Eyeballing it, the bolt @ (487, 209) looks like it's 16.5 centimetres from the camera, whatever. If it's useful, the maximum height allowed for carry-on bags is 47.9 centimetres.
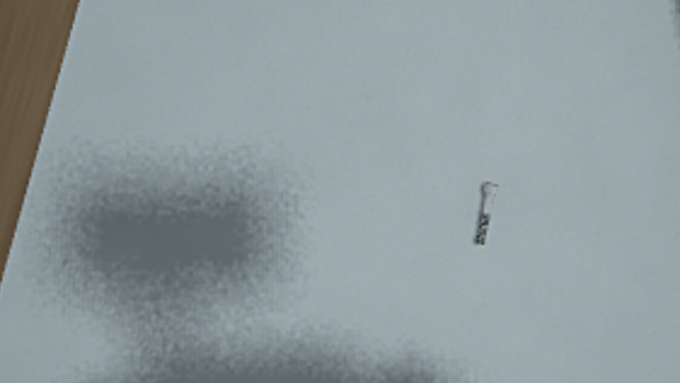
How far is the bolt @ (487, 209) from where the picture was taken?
21.4 centimetres
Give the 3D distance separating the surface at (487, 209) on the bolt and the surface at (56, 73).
14.5 centimetres
